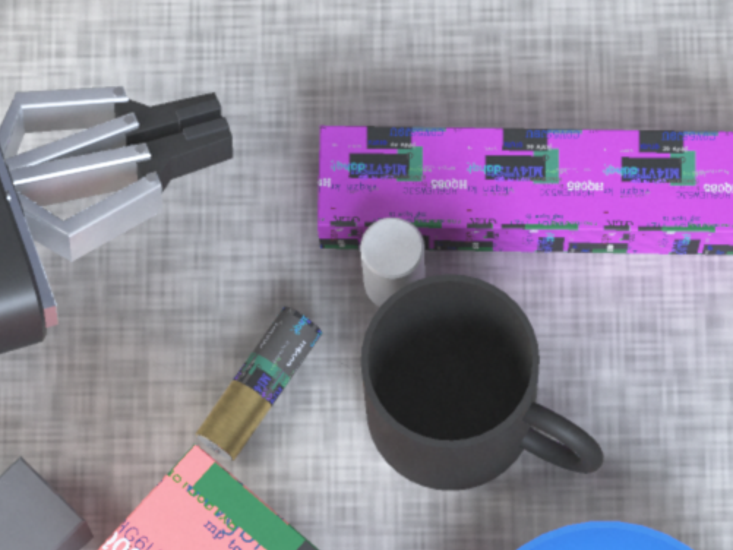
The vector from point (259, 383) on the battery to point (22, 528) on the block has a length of 0.12 m.
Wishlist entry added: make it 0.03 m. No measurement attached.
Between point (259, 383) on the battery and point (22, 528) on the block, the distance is 0.12 m.
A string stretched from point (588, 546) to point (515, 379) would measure 0.09 m.
